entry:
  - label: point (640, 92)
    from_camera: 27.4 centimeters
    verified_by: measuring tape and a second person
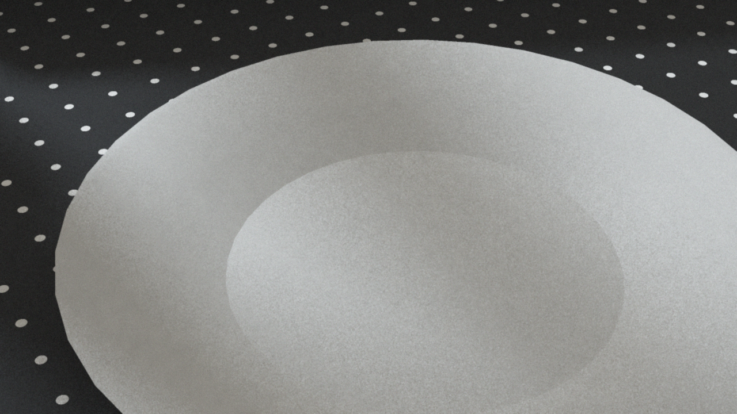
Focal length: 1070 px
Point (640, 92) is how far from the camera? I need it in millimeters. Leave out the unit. 274
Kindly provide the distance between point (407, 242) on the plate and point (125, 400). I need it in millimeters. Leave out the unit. 81
